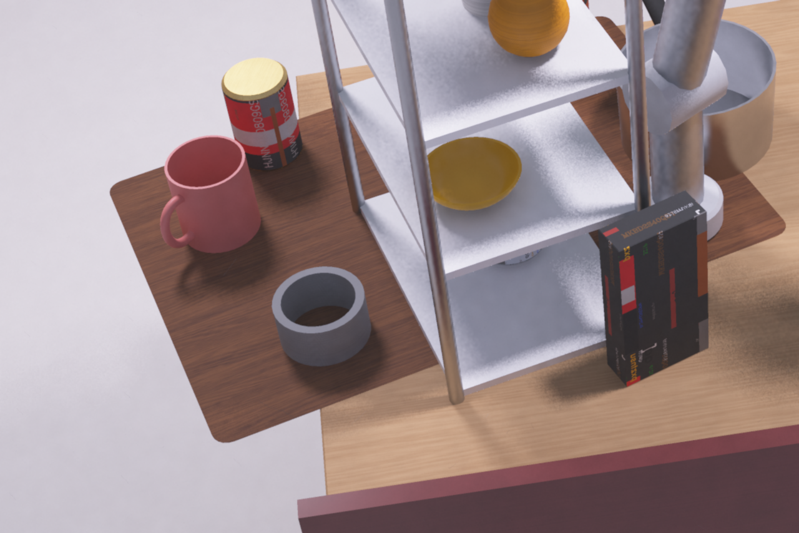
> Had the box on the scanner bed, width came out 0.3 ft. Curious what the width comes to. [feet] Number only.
0.3
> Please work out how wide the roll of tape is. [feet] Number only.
0.3
